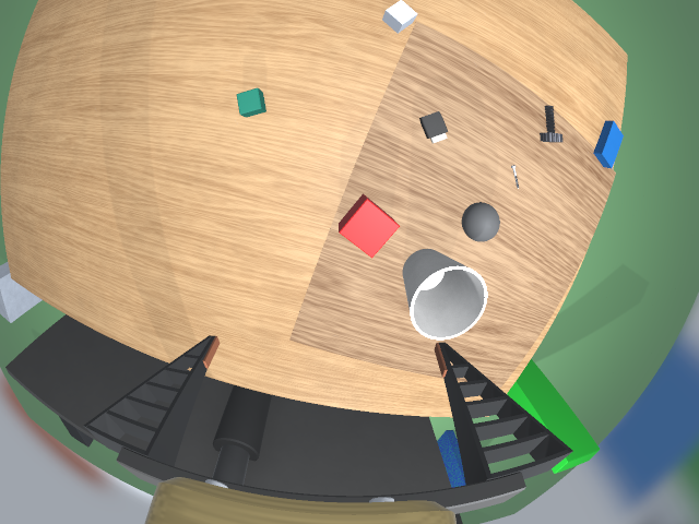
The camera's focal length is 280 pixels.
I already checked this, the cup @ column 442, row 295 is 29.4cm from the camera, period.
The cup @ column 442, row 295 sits 29.4cm from the camera.
